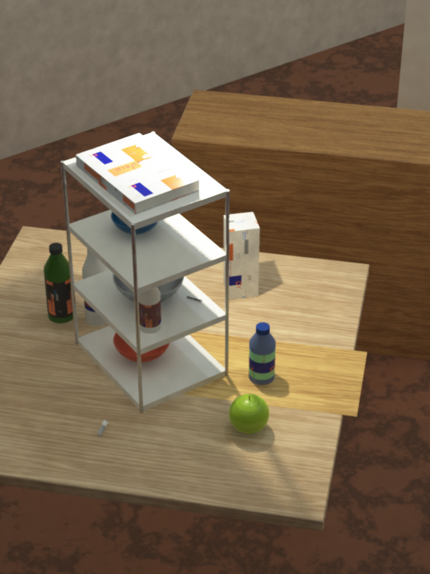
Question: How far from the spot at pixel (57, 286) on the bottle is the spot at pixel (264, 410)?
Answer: 0.59m

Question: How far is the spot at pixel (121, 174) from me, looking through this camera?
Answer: 2.6m

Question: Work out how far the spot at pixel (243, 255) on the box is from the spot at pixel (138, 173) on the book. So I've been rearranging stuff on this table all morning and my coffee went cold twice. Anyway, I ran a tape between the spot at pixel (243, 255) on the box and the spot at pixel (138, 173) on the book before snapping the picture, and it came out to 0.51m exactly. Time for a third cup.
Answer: 0.51m

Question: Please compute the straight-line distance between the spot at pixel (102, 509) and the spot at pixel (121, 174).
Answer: 1.45m

